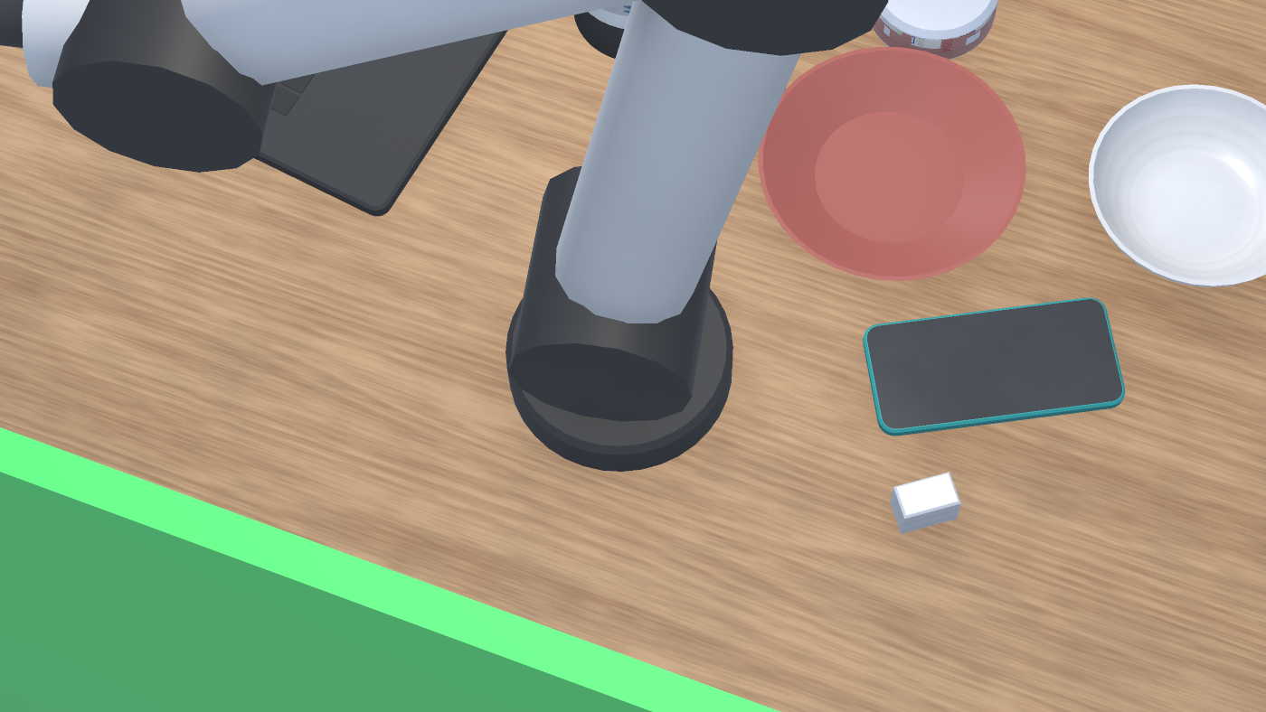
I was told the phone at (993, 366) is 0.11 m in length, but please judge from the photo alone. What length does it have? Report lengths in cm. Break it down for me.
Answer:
Depth ≈ 147.5 cm
Endpoints: (870, 382), (1115, 350)
Size in pixels = sqrt((1115 - 870)^2 + (382 - 350)^2) = 247 px
Focal length ≈ 2410 px
True size = depth * size in pixels / focal length = 147.5 * 247 / 2410 = 15.1 cm
